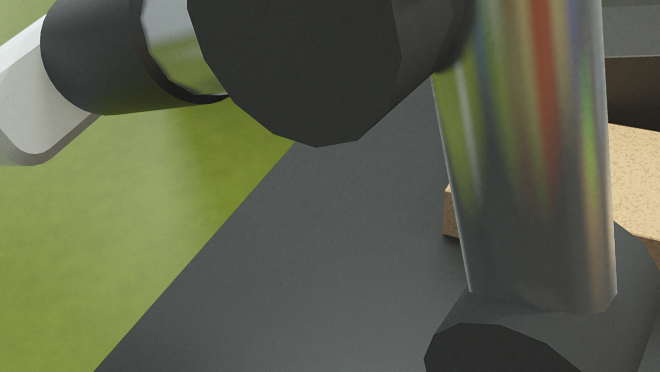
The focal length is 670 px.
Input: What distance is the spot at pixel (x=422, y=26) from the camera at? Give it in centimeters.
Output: 14.6cm.
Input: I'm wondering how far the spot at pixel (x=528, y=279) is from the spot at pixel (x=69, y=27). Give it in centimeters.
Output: 17.7cm.
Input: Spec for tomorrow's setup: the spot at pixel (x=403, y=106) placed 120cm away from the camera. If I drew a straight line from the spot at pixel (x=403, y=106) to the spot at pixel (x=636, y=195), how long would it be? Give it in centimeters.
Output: 23.2cm.
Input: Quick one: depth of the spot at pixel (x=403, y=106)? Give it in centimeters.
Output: 59.7cm.
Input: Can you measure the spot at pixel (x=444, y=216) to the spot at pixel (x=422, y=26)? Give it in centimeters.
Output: 30.7cm.
